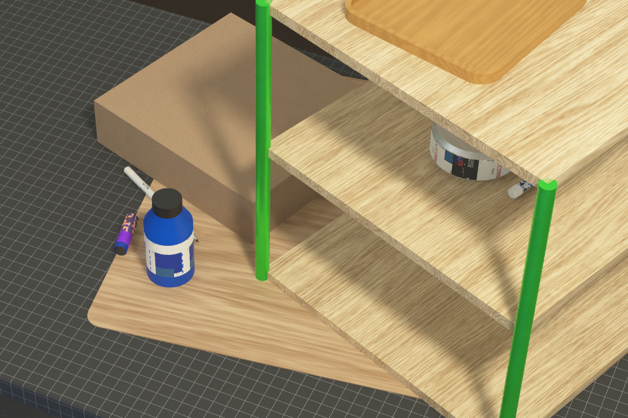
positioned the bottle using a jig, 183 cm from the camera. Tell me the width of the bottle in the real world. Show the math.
Depth = 183.0 cm (given)
Edges: (144, 239), (193, 236)
Span in the image = √((193 − 144)² + (239 − 236)²) = 49 px
Focal length ≈ 1610 px
Real span = depth × span in the image / focal length = 183.0 × 49 / 1610 = 5.6 cm
